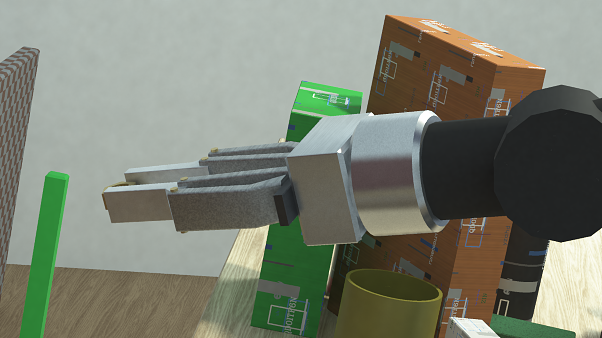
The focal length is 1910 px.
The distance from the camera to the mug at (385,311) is 1580 millimetres.
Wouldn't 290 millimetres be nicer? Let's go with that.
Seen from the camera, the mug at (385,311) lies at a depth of 1580 millimetres.
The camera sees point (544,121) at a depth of 987 millimetres.
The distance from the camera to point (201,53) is 4860 millimetres.
